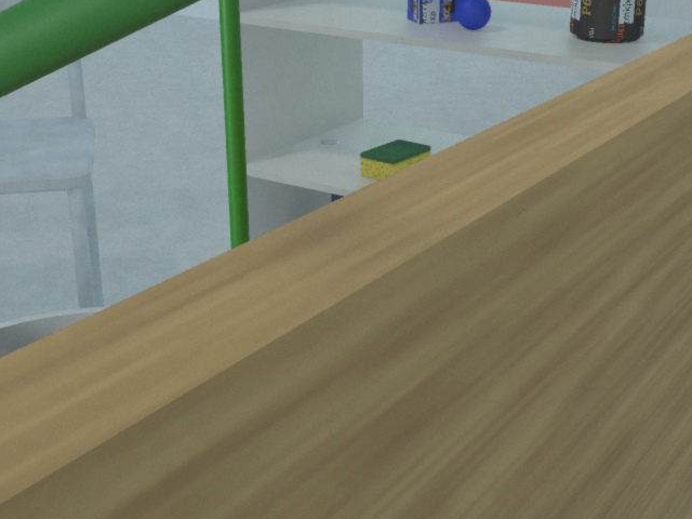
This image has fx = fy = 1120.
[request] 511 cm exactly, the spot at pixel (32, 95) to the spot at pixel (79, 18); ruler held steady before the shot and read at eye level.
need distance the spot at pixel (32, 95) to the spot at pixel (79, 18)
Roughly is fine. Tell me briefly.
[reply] Using the given value, 511 cm.
